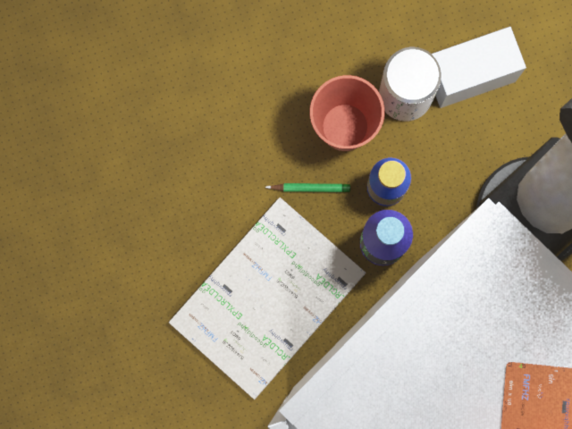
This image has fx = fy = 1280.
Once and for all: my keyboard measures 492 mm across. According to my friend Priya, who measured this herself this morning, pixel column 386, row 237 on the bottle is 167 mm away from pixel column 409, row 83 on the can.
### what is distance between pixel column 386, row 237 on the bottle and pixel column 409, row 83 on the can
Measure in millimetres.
167 mm

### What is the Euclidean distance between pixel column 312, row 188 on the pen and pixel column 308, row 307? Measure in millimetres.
Roughly 132 mm

